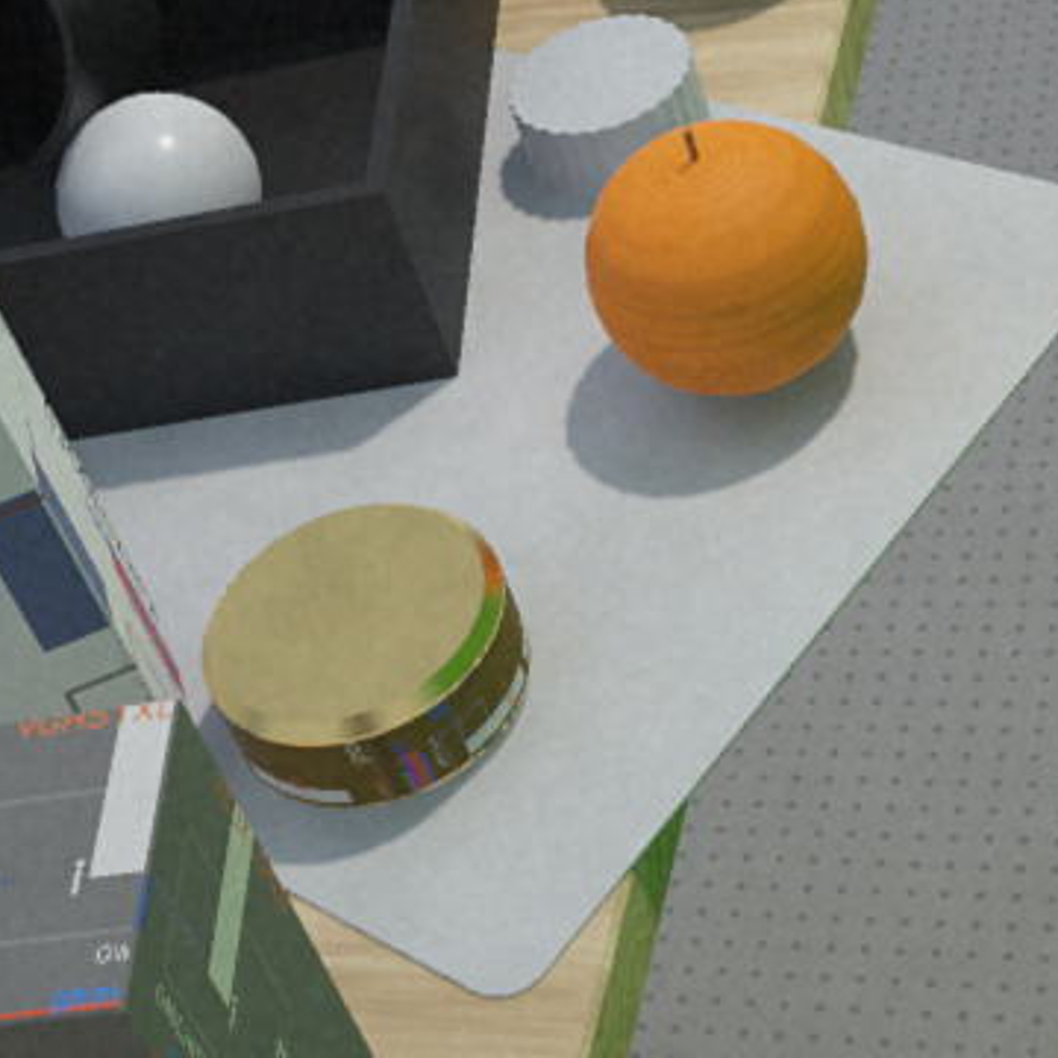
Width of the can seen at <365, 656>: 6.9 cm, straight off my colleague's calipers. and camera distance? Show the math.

Physical span = 6.9 cm, as given
Edges: (228, 724), (506, 585)
Span in the image = sqrt((506 - 228)^2 + (724 - 585)^2) = 311 px
Focal length: about 2790 px
Distance = focal length * physical span / span in the image = 2790 * 6.9 / 311 = 61.9 cm
